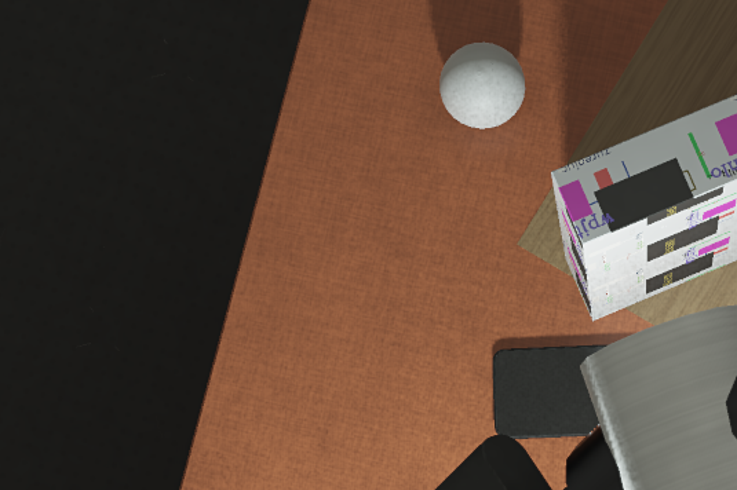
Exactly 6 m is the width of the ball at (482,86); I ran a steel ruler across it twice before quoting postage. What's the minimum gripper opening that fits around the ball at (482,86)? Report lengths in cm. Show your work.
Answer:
6 m can't be right, so I'll go by the picture.
Depth ≈ 176.4 cm
Edges: (440, 85), (524, 85)
Apparent size = 524 - 440 = 84 px
Focal length ≈ 2290 px
Actual size = depth × apparent size / focal length = 176.4 × 84 / 2290 = 6.5 cm
